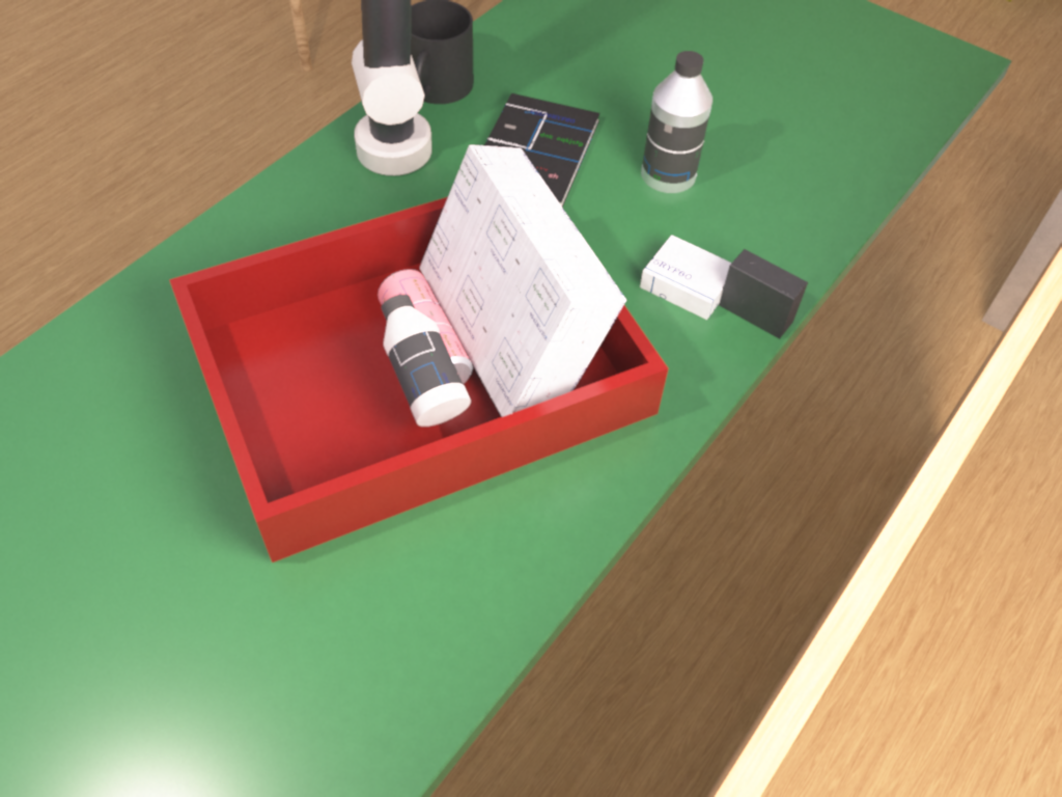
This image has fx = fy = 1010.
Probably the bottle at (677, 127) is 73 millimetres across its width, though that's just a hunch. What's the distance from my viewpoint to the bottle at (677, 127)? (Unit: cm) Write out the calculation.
Physical size ≈ 6.5 cm
Opposite edges: (649, 117), (706, 126)
Size in the image = √((706 − 649)² + (126 − 117)²) = 58 px
Depth = focal length × physical size / size in the image = 1010 × 6.5 / 58 = 113.2 cm
